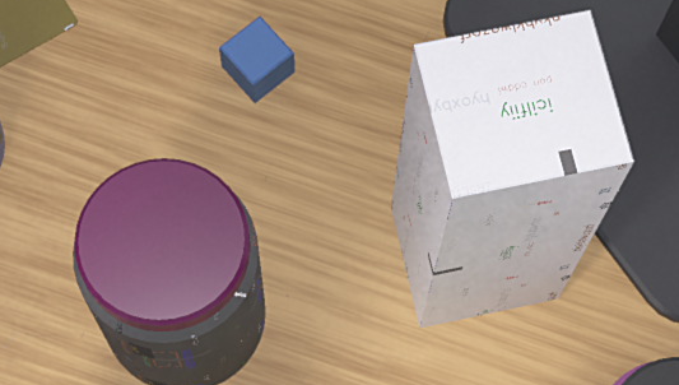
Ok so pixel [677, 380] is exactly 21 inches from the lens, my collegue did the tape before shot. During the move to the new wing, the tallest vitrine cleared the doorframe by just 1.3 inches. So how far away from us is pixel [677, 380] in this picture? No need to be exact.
21 inches
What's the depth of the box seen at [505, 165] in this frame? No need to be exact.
19 inches
